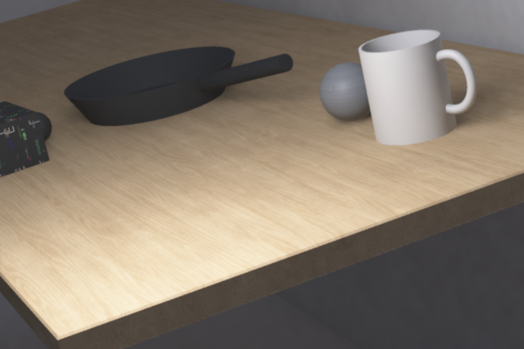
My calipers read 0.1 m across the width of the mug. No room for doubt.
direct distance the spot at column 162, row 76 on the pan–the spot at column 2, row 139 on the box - 0.32 m
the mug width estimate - 0.1 m
